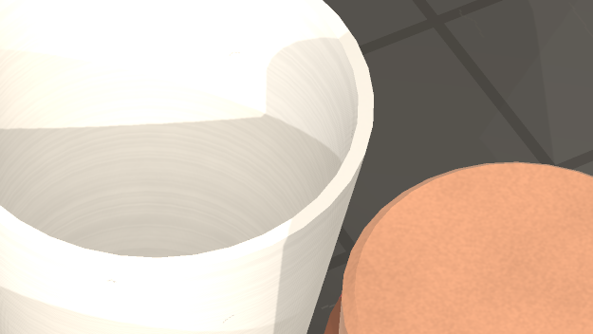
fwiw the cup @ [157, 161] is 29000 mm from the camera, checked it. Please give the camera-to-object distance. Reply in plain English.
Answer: 29000 mm can't be right. It looks like about 714 mm.
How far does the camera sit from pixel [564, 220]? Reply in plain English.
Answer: Roughly 571 mm.
